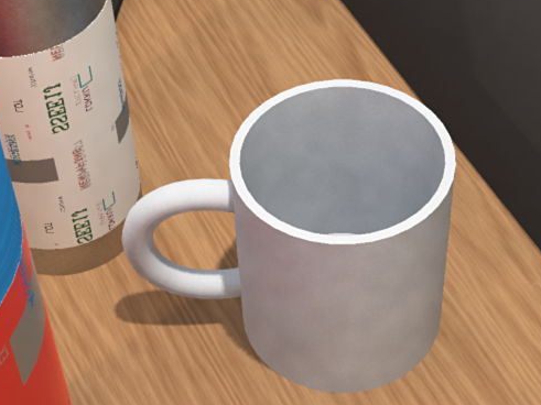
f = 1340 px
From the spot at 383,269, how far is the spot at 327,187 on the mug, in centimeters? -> 7.3cm
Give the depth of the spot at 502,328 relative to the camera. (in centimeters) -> 45.8cm
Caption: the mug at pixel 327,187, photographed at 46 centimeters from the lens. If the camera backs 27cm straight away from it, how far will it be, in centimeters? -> 73cm
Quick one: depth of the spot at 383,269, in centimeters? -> 39.3cm
